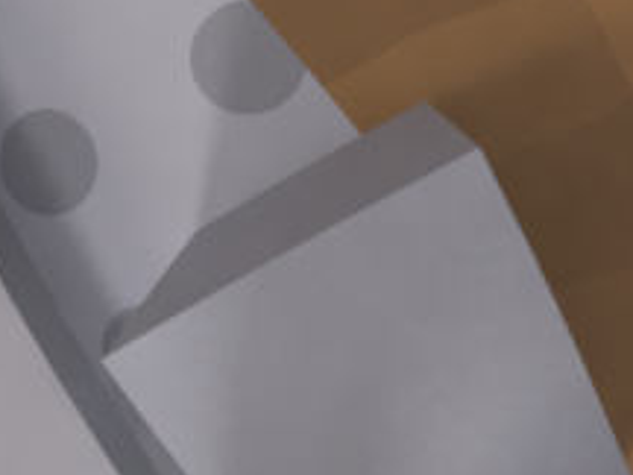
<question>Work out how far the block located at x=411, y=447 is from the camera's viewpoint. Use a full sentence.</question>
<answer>In camera coordinates, the block located at x=411, y=447 has a depth of 0.068 meters.</answer>
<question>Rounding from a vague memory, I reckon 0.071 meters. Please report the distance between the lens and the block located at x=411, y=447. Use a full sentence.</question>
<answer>The z-distance from the camera to the block located at x=411, y=447 is 0.068 meters.</answer>
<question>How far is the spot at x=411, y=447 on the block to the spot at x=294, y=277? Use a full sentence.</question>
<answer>As the crow flies, the spot at x=411, y=447 on the block to the spot at x=294, y=277 is 0.02 meters.</answer>
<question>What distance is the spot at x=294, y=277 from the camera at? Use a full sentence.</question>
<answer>The spot at x=294, y=277 sits 0.064 meters from the camera.</answer>
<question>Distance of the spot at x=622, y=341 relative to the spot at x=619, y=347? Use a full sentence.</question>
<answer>Going straight from the spot at x=619, y=347 to the spot at x=622, y=341 covers 0.001 meters.</answer>
